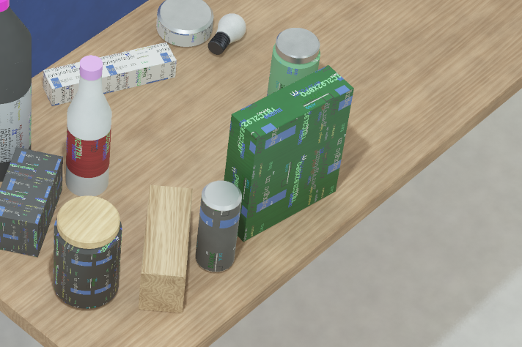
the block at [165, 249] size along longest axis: 0.6 ft.
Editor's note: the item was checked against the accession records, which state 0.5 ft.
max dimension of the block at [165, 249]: 0.5 ft.
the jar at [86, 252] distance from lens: 7.2 ft.
